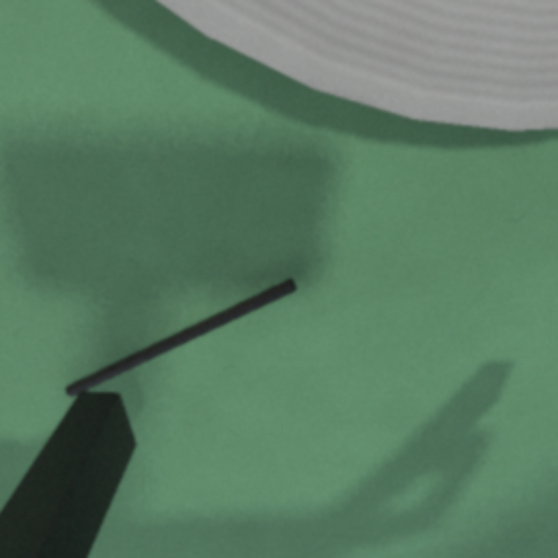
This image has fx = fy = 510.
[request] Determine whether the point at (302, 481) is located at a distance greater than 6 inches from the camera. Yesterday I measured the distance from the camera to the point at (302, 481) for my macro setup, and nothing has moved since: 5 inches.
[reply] no
